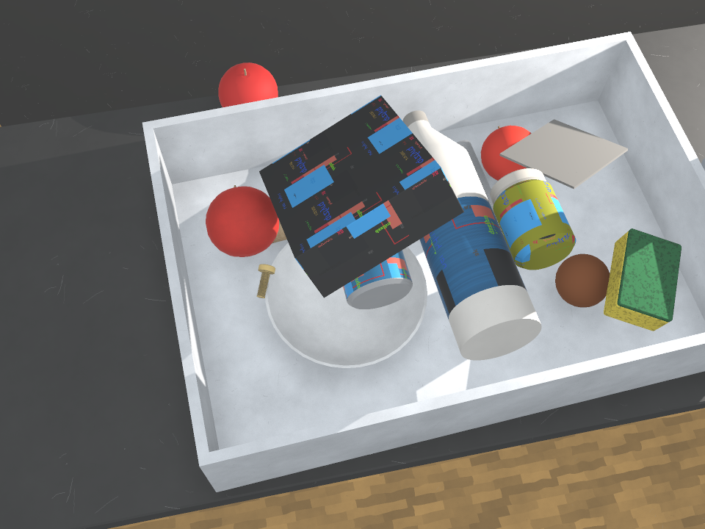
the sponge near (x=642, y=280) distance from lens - 874 mm
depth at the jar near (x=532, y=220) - 833 mm
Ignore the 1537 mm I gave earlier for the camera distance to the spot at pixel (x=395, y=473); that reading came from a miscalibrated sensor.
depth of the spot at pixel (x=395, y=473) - 1547 mm
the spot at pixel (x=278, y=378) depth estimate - 900 mm
